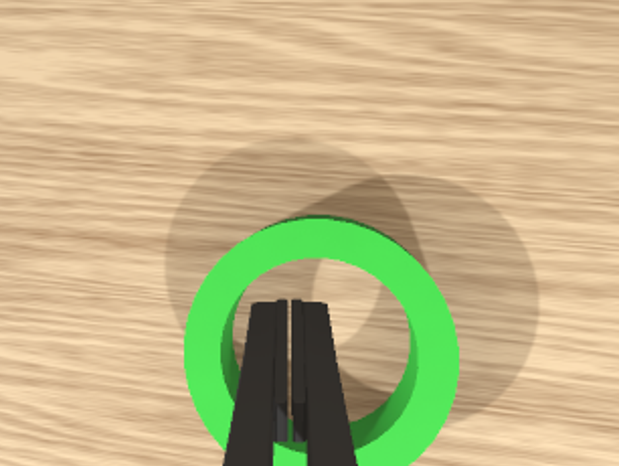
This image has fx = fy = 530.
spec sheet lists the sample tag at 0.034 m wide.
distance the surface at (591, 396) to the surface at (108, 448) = 0.208 m
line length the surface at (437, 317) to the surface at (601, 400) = 0.082 m
